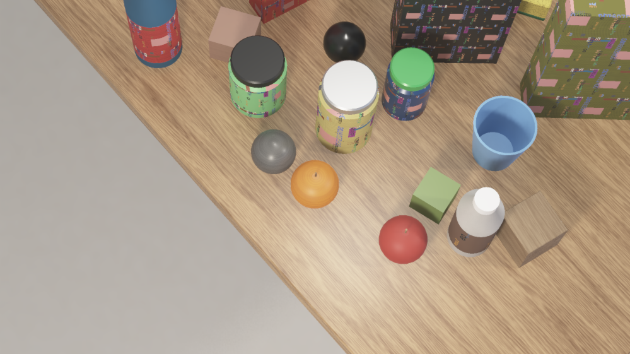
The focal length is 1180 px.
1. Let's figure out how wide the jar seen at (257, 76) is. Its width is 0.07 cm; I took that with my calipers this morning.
Roughly 0.07 m. The 0.07 cm figure must have the wrong number or unit.
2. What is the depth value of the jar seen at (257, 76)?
1.44 m
